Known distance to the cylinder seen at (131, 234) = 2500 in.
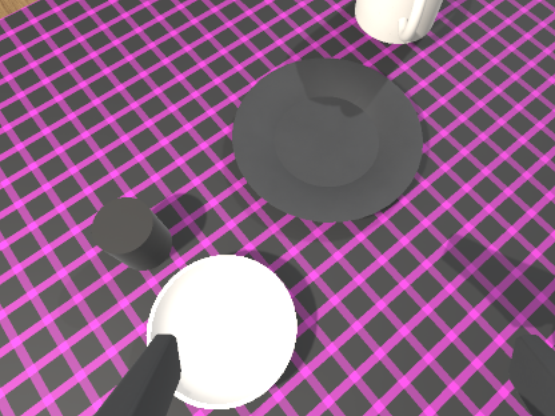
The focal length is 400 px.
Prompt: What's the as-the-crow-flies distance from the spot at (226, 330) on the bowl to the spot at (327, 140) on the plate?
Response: 7.2 in

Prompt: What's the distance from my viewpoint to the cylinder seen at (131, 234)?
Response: It looks closer to 11.3 in, so I'd double-check that 2500 in.

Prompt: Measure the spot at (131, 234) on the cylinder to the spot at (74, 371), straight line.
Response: 4.4 in

